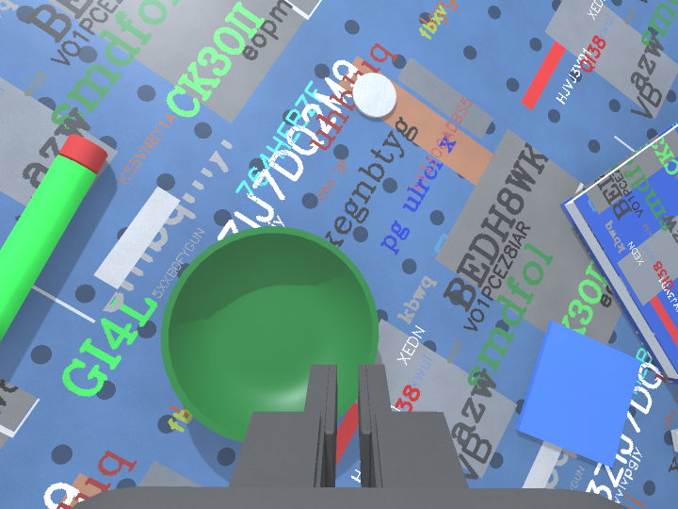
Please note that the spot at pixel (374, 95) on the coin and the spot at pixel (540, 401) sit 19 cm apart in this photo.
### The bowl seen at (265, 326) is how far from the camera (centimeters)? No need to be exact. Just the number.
22

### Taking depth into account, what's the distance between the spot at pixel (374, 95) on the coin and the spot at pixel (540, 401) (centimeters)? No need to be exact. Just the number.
19

